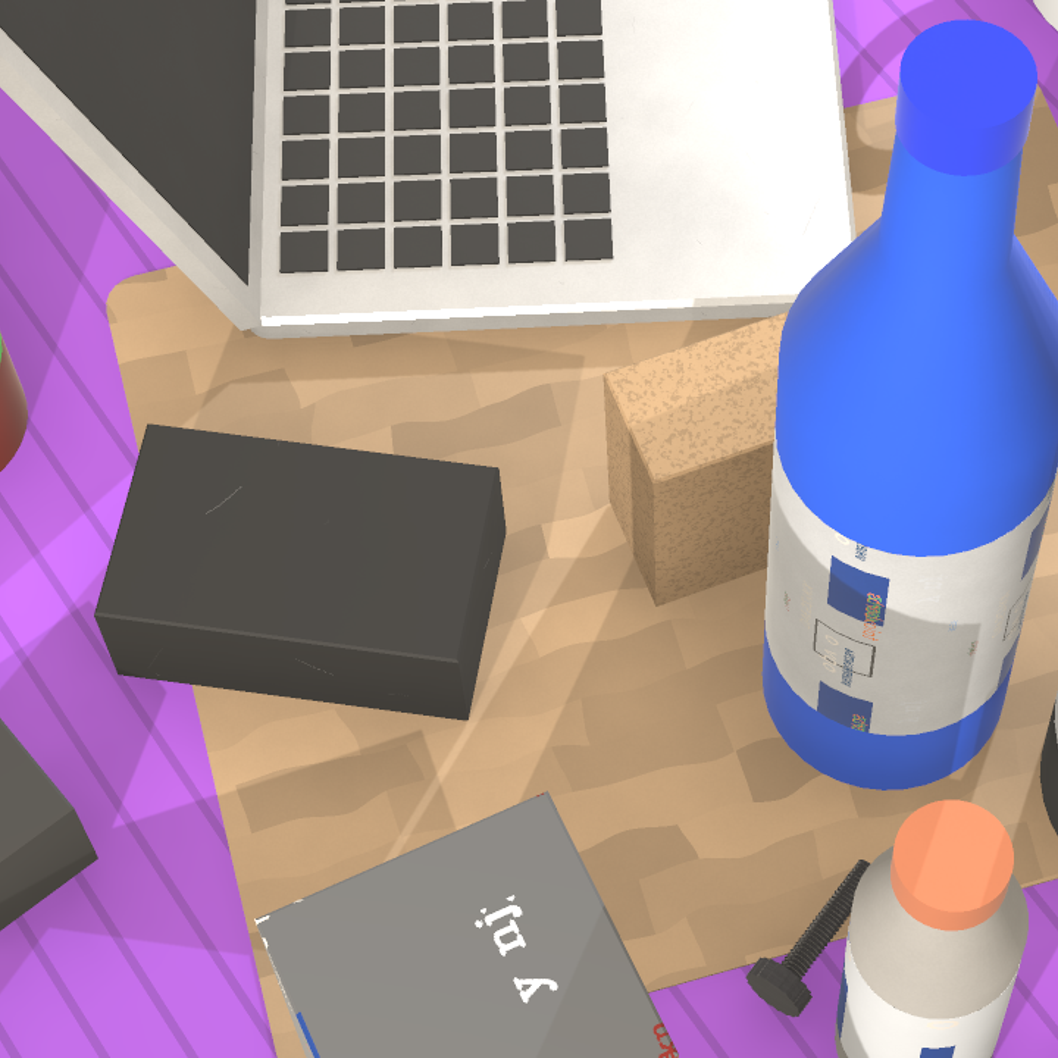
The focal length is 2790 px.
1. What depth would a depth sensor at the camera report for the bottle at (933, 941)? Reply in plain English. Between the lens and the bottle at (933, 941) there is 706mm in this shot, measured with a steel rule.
The z-distance from the camera to the bottle at (933, 941) is 706mm.
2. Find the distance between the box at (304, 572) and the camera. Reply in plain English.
Seen from the camera, the box at (304, 572) lies at a depth of 841mm.
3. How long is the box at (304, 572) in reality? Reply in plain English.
Along its longest axis, the box at (304, 572) measures 115mm.
